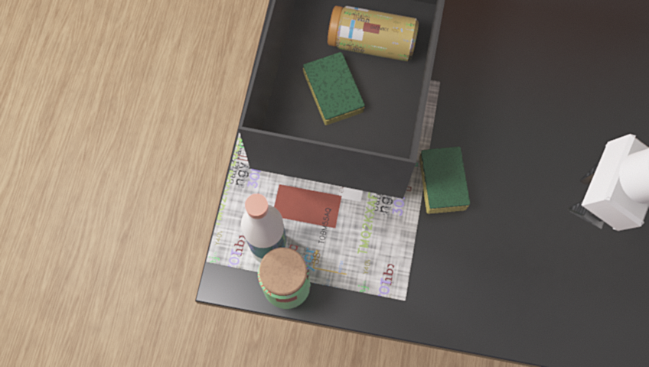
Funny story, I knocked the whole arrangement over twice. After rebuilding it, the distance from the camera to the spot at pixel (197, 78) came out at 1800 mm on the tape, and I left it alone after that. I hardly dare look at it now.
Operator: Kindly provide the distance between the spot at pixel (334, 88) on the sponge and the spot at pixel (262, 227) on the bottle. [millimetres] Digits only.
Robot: 273
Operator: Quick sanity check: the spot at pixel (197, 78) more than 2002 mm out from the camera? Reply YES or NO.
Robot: NO
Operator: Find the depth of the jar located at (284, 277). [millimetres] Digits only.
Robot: 823
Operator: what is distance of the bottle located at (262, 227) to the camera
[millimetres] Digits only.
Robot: 795
